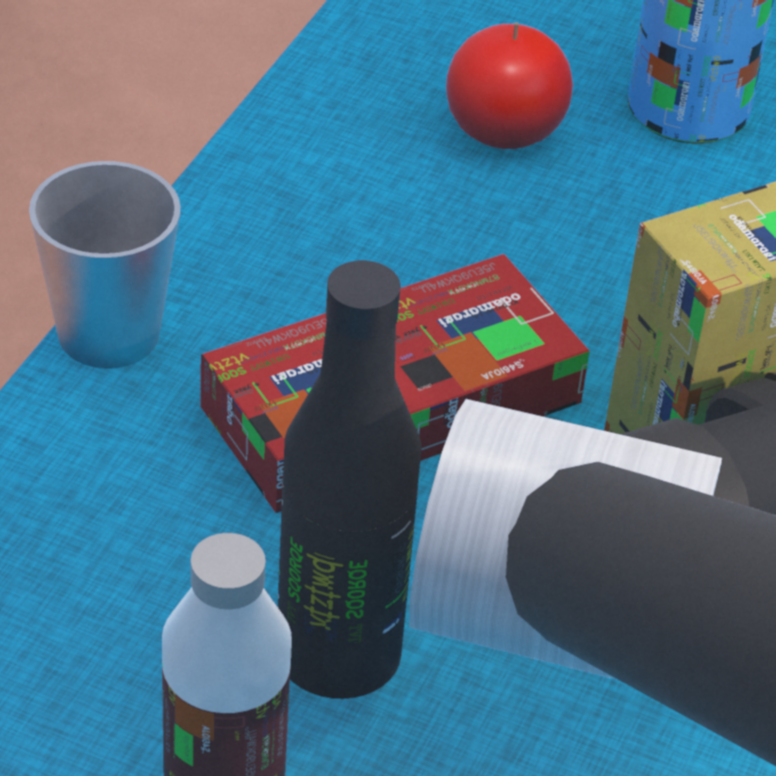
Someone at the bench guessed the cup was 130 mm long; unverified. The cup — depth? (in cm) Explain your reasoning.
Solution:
Physical size: about 10.7 cm
Endpoints: (79, 362), (112, 161)
Apparent size = sqrt((112 - 79)^2 + (362 - 161)^2) = 204 px
Focal length: about 2430 px
Depth = focal length * physical size / apparent size = 2430 * 10.7 / 204 = 127.5 cm
